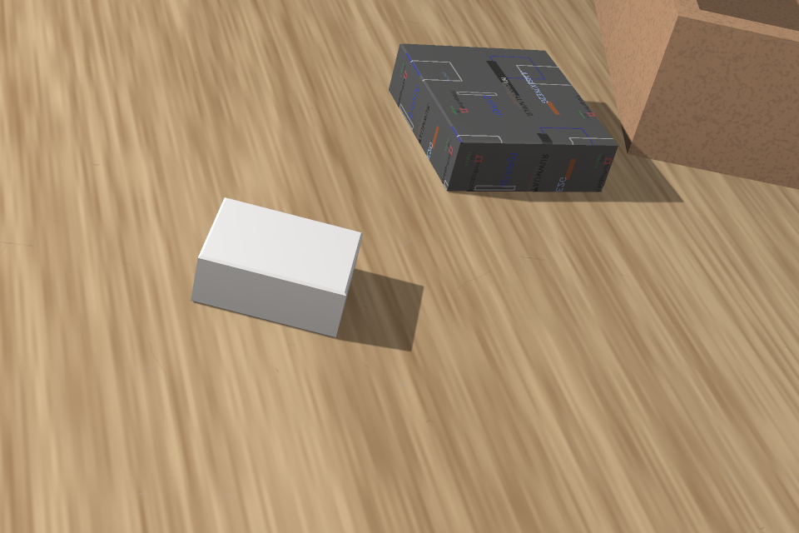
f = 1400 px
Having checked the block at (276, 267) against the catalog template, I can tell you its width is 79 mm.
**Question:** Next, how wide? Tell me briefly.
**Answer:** It's 79 mm, as stated.

